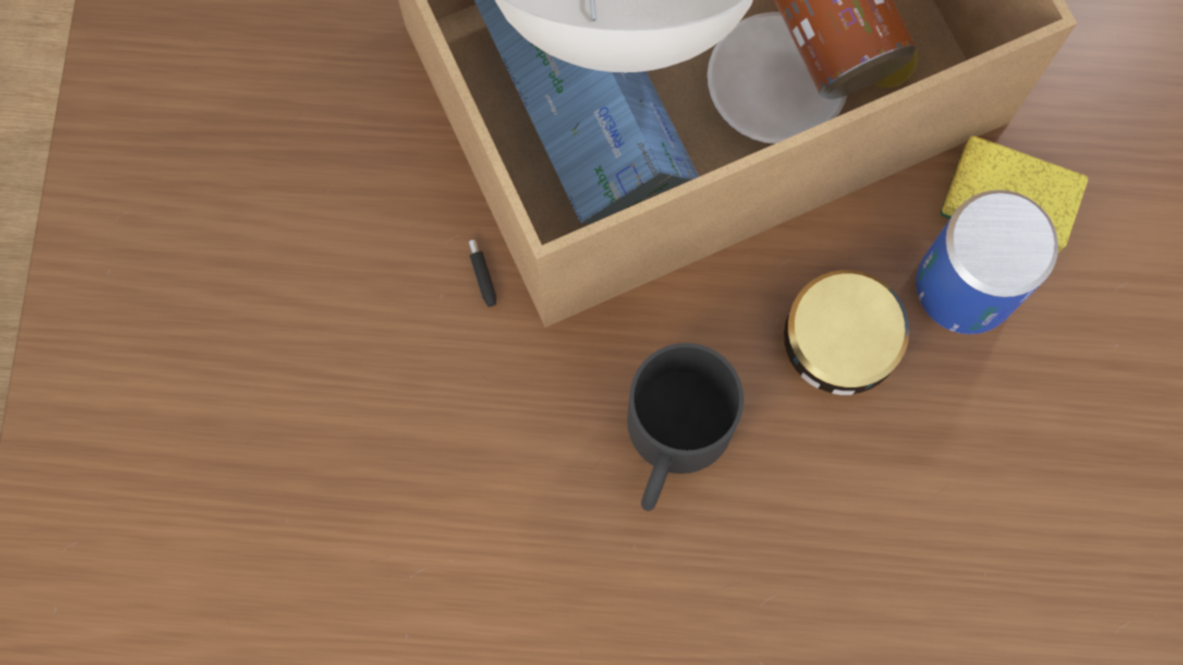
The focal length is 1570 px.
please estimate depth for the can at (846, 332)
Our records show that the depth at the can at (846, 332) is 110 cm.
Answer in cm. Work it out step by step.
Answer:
Distance from the camera = 110.0 cm (given)
Answer: 110.0 cm
